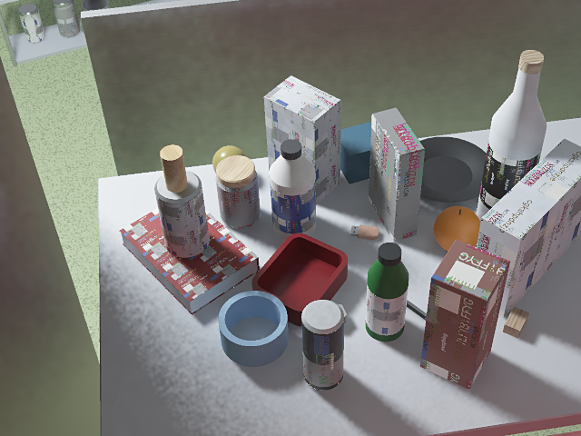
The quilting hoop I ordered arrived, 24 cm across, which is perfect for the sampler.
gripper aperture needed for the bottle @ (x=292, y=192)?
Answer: Roughly 6.5 cm.
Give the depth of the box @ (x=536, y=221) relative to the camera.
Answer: Roughly 118.5 cm.
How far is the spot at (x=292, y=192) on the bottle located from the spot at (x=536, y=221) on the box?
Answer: Roughly 34.6 cm.
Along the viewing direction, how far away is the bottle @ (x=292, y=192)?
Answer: Roughly 132.2 cm.
